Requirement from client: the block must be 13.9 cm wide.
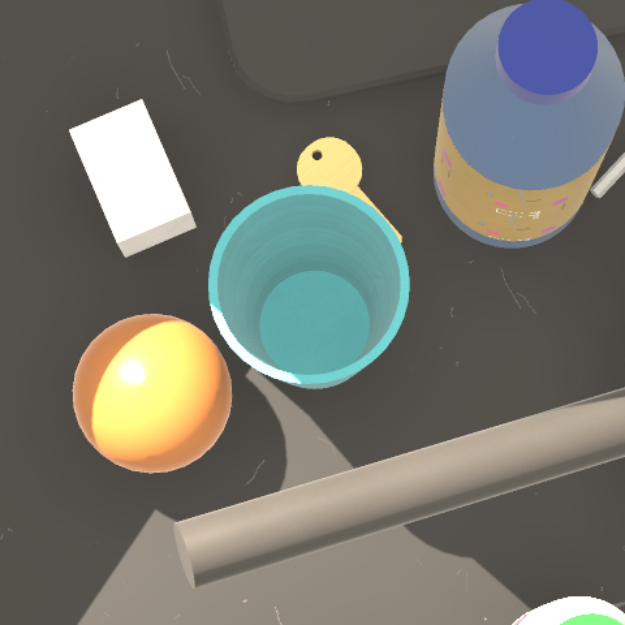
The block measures 2.8 cm across.
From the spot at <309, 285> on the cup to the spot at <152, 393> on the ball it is 8.8 cm.
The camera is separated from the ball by 82.9 cm.
